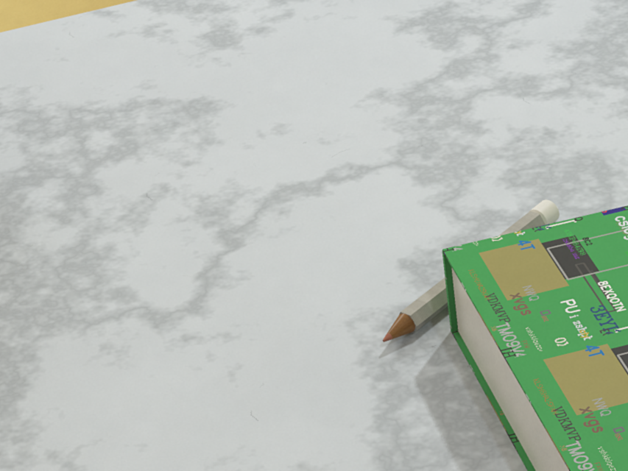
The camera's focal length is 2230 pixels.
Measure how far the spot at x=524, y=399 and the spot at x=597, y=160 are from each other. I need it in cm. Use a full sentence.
The Euclidean distance from the spot at x=524, y=399 to the spot at x=597, y=160 measures 18.1 cm.
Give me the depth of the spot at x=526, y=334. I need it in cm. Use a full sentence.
The spot at x=526, y=334 is at a depth of 67.3 cm.
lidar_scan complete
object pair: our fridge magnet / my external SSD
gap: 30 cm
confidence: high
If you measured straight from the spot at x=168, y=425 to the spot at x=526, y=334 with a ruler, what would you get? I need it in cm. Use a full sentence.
In the real scene, the spot at x=168, y=425 and the spot at x=526, y=334 are separated by 12.1 cm, point to point.
